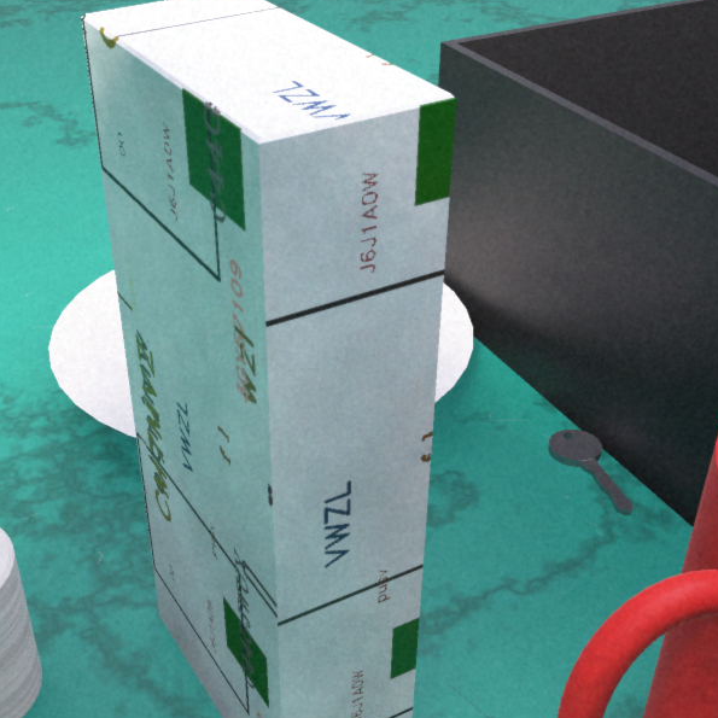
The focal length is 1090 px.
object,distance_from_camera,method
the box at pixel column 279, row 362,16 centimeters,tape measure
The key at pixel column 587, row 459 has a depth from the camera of 32.1 centimeters.
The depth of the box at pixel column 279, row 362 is 16 centimeters.
